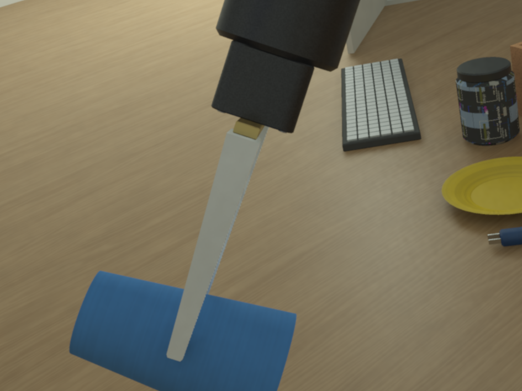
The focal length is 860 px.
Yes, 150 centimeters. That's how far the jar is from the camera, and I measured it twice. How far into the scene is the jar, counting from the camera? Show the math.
Depth ≈ 150.0 cm, as given
There's nothing to calculate: the depth is 150.0 cm.
